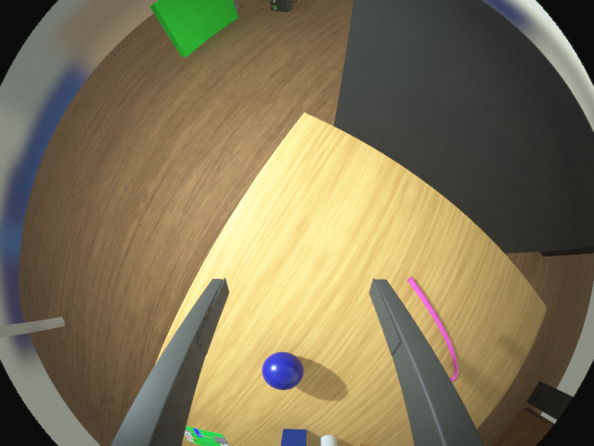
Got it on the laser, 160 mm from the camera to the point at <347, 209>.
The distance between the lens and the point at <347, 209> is 160 mm.
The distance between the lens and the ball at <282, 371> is 117 mm.
